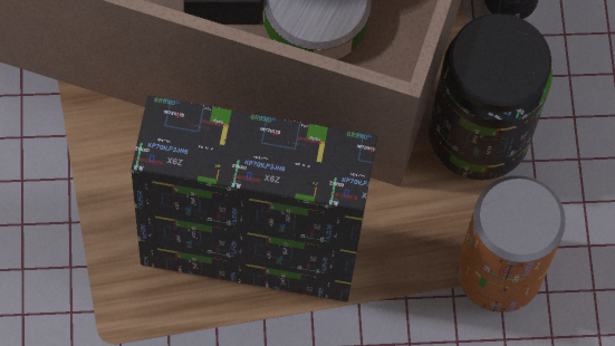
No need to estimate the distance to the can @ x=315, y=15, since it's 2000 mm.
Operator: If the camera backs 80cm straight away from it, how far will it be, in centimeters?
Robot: 280
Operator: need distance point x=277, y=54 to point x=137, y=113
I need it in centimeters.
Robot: 24
